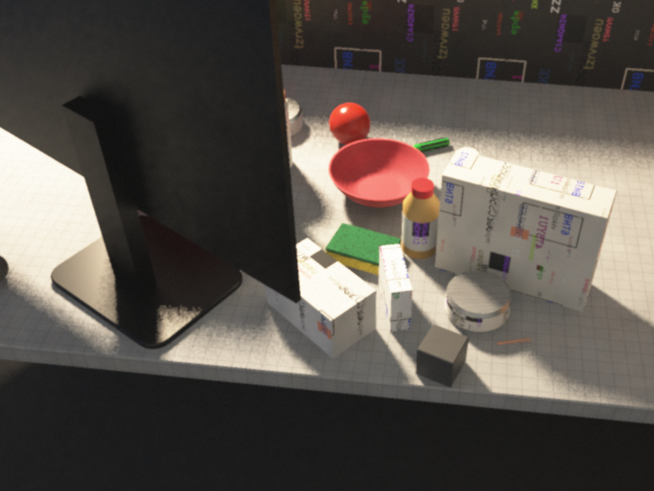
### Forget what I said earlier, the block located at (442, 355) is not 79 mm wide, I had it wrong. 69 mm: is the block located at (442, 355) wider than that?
No.

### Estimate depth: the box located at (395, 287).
Estimated at 994 mm.

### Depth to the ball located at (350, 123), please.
I'd estimate 1278 mm.

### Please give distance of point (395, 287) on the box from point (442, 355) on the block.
I get 105 mm.

